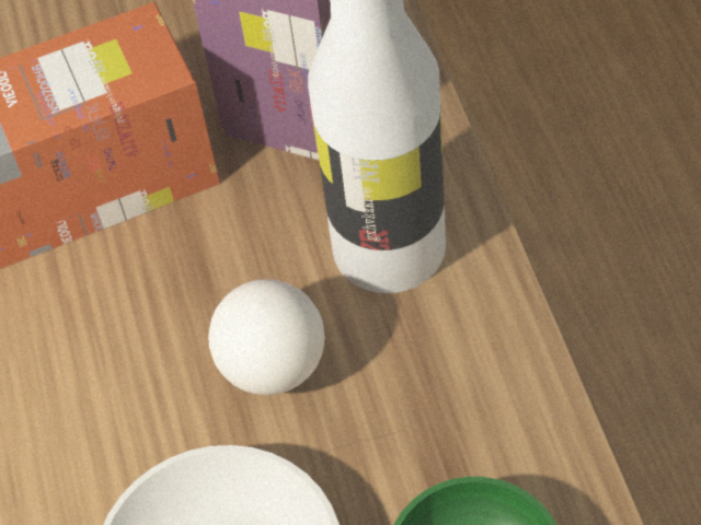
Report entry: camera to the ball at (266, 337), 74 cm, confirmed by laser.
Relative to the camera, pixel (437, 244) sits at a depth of 80 cm.
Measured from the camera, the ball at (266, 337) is 74 cm away.
